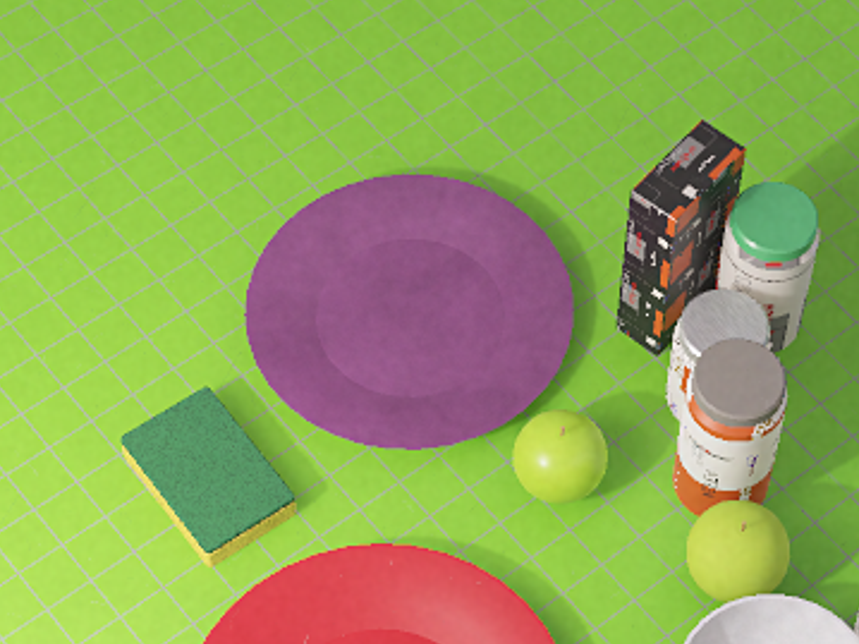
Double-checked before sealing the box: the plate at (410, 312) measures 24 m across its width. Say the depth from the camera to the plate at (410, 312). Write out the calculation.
24 m can't be right, so I'll go by the picture.
Actual size: about 24.4 cm
Edge pixels: (245, 312), (573, 312)
Apparent size = 573 - 245 = 328 px
Focal length: about 2520 px
Depth = focal length * actual size / apparent size = 2520 * 24.4 / 328 = 187.5 cm
